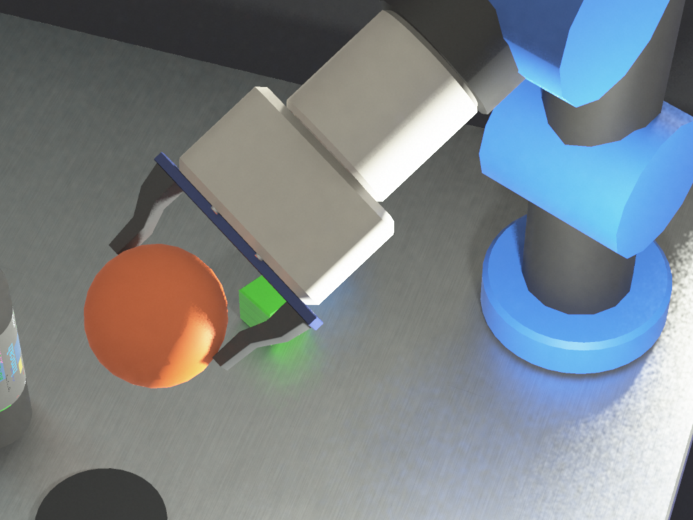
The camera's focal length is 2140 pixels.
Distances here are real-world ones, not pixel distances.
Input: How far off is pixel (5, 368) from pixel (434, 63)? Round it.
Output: The 3D distance between pixel (434, 63) and pixel (5, 368) comes to 20 inches.
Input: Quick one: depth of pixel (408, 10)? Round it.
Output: Pixel (408, 10) is at a depth of 42 inches.
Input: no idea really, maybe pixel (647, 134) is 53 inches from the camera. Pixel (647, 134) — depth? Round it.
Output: Measured from the camera, pixel (647, 134) is 55 inches away.
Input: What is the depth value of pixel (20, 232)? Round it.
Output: The range from the camera to pixel (20, 232) is 65 inches.
